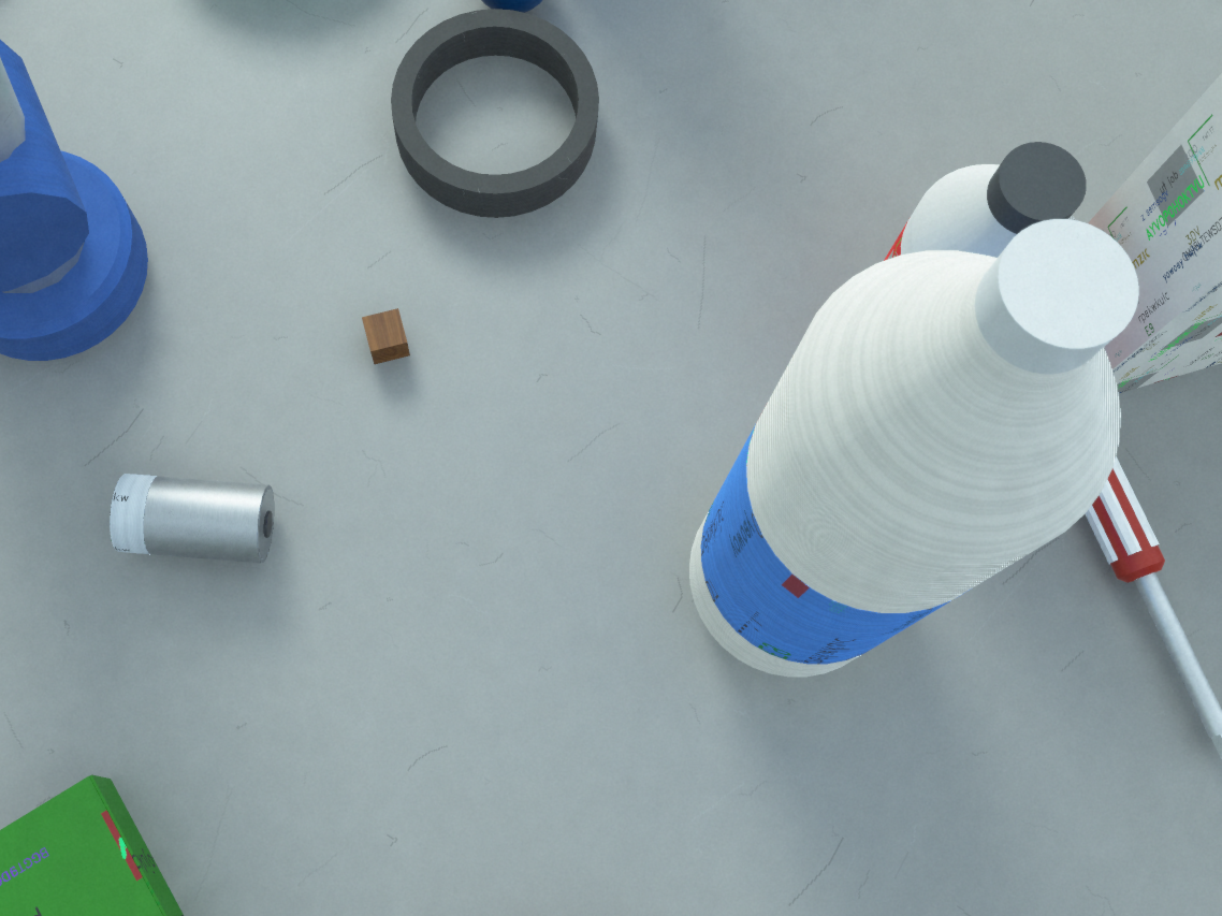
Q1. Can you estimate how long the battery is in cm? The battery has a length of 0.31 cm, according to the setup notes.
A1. It looks closer to 6.5 cm, so I'd double-check that 0.31 cm.

